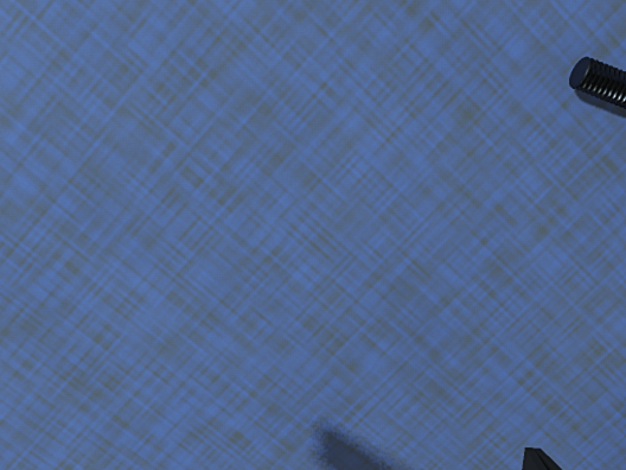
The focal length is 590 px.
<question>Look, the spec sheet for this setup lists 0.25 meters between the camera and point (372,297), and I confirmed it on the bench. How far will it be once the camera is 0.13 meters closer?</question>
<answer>0.12 meters</answer>
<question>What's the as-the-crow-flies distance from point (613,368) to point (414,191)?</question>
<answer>0.123 meters</answer>
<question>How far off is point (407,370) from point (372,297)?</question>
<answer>0.038 meters</answer>
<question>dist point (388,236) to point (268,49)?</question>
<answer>0.088 meters</answer>
